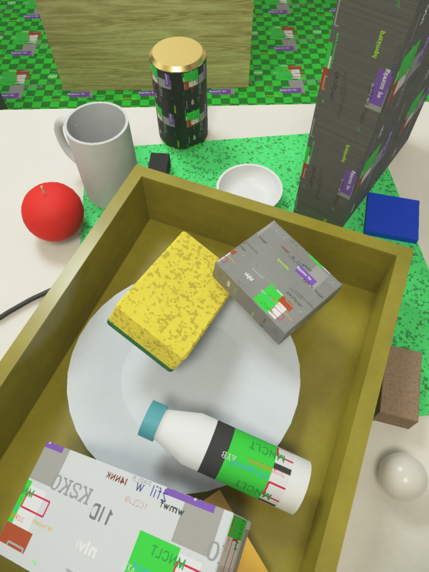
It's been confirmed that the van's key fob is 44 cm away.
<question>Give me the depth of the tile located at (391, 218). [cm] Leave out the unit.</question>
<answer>55.9</answer>
